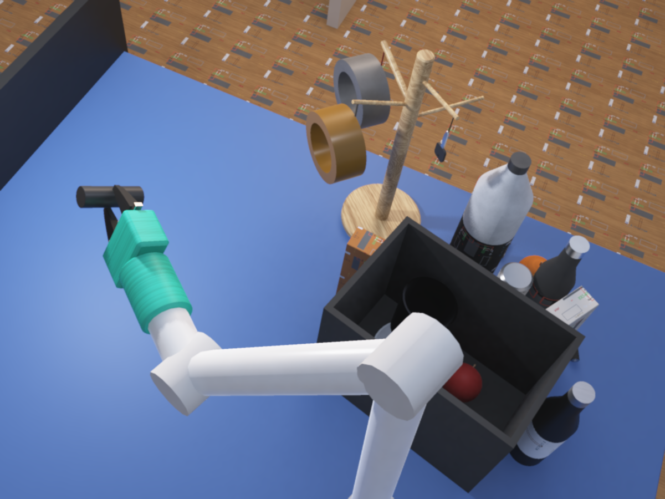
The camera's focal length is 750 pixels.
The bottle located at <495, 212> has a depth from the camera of 110 centimeters.
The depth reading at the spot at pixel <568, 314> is 110 centimeters.
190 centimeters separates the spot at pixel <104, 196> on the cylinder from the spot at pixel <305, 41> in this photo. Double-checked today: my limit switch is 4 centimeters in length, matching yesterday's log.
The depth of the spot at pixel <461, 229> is 117 centimeters.
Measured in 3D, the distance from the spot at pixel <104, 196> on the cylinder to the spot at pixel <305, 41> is 190 centimeters.
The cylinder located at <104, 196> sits 87 centimeters from the camera.
